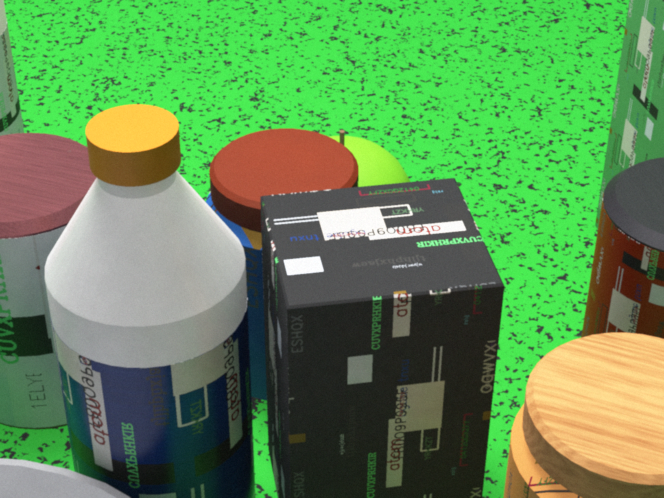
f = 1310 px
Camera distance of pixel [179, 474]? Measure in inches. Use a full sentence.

Relative to the camera, pixel [179, 474] sits at a depth of 18.6 inches.

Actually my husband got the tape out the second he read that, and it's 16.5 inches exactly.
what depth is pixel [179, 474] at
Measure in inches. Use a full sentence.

The z-distance from the camera to pixel [179, 474] is 16.5 inches.

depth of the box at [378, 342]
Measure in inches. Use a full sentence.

The z-distance from the camera to the box at [378, 342] is 15.5 inches.

